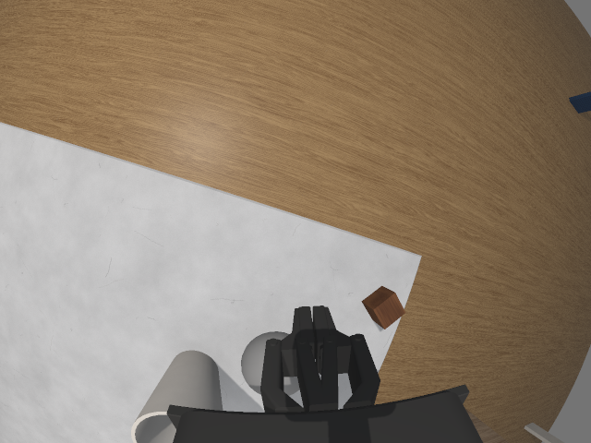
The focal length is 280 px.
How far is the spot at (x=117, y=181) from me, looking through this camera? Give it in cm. 23.1
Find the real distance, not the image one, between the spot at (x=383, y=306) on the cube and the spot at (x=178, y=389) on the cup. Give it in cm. 20
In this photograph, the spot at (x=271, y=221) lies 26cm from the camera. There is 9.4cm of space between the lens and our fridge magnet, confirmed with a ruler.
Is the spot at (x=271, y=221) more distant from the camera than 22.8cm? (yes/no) Yes
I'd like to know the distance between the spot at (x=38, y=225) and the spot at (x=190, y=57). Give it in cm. 101.3
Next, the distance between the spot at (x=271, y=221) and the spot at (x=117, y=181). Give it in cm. 15.6
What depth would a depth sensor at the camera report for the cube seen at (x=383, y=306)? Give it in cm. 25.6
